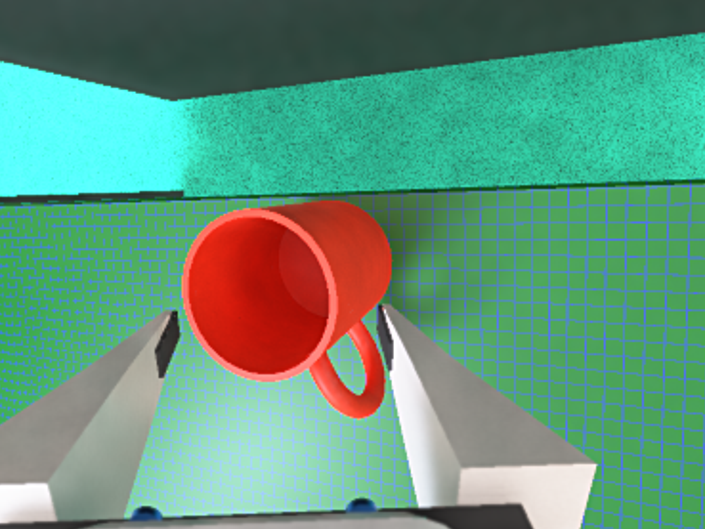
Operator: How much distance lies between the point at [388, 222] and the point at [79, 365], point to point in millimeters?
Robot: 267 mm
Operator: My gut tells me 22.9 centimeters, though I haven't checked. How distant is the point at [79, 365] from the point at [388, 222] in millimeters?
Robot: 267 mm
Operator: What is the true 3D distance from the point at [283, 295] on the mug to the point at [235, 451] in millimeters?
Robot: 121 mm
